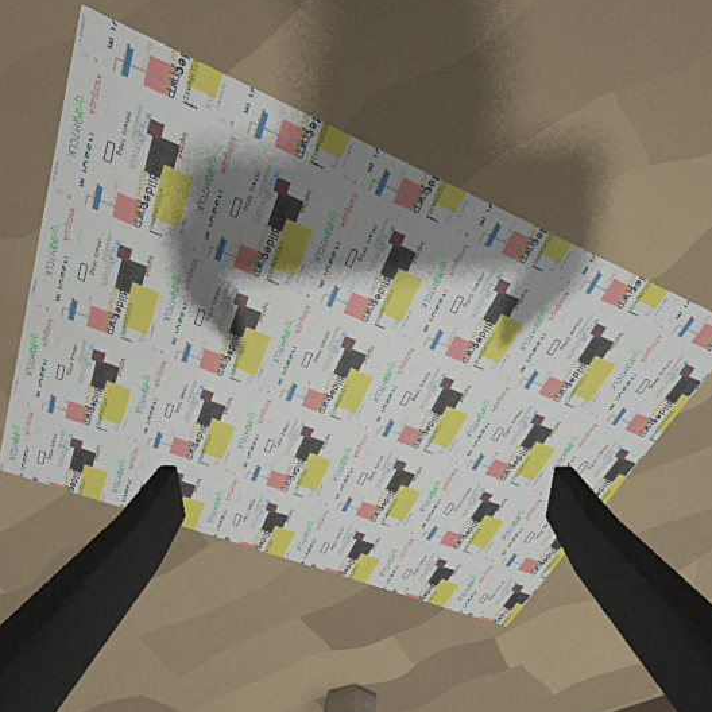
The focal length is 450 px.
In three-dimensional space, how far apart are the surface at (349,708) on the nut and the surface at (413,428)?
20 cm

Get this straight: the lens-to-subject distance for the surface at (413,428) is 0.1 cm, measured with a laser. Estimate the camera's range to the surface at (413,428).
About 22 cm, going by the photo. Is 0.1 cm a typo?

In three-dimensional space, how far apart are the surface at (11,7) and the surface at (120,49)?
4 cm

